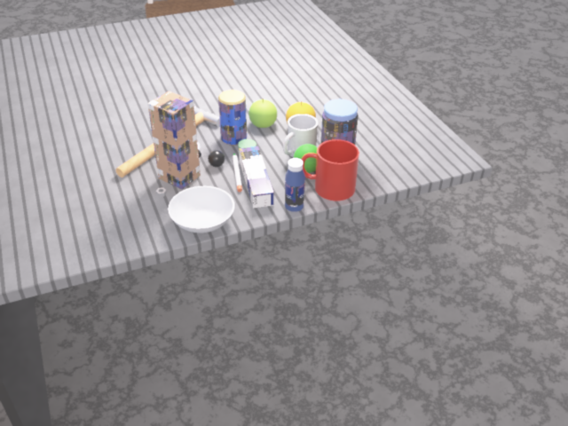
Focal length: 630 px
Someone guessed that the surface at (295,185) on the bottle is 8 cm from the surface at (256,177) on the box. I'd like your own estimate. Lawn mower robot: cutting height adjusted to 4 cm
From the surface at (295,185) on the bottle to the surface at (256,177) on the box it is 12 cm.
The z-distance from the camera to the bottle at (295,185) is 132 cm.
